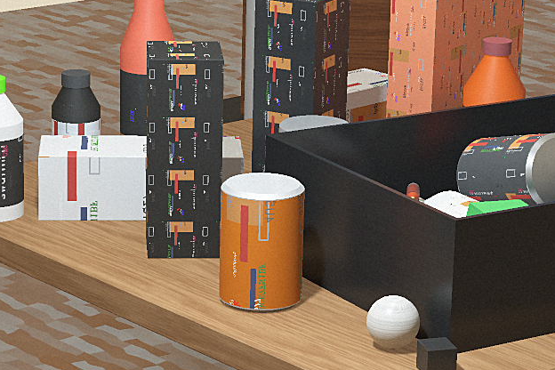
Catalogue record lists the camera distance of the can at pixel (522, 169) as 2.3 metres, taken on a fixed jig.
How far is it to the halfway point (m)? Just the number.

1.15

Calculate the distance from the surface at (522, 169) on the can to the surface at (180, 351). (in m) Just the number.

2.71

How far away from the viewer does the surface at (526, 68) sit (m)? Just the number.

7.66

